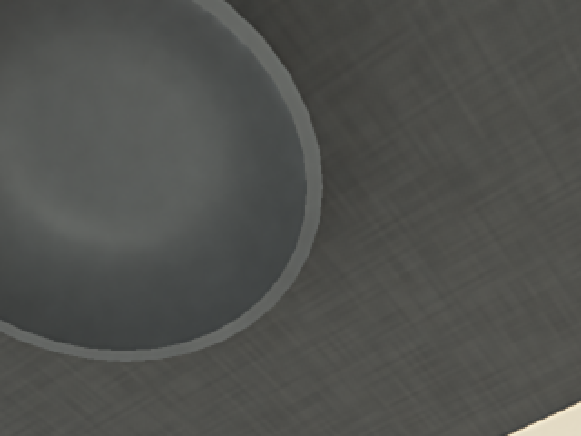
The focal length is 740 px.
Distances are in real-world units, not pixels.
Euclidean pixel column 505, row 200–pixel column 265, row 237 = 5.6 cm
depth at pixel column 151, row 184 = 16.6 cm
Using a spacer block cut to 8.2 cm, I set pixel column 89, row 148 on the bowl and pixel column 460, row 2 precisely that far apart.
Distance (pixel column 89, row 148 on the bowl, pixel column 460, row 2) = 8.2 cm
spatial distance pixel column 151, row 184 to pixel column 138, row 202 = 0.6 cm
